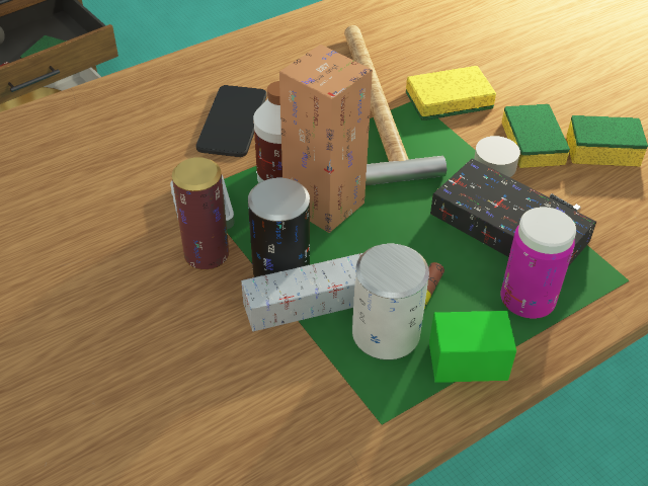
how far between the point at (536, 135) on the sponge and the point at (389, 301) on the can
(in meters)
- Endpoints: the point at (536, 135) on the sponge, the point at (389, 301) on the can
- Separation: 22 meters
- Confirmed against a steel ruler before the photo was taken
Roughly 0.416 meters. The 22 meters figure must have the wrong number or unit.
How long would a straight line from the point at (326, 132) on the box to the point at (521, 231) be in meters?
0.235 meters.
